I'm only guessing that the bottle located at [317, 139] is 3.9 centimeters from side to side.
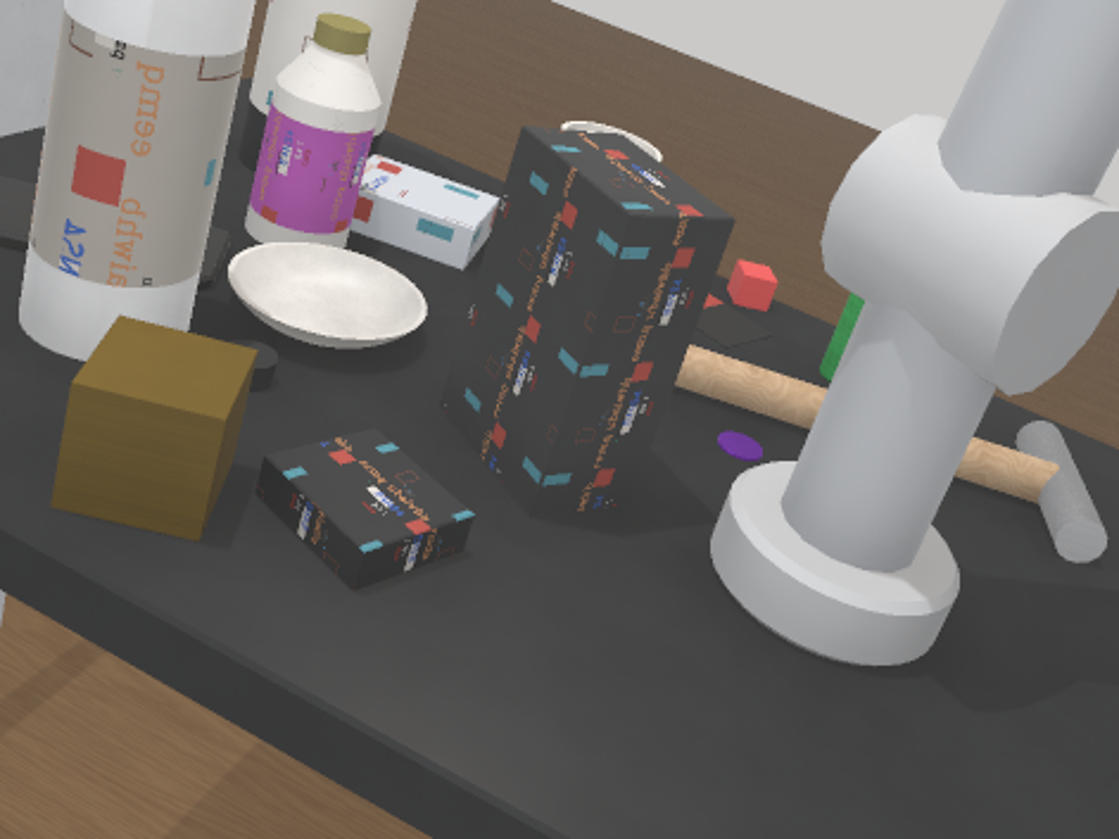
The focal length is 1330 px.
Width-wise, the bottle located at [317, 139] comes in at 5.7 centimeters.
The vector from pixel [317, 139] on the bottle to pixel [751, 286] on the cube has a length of 31 centimeters.
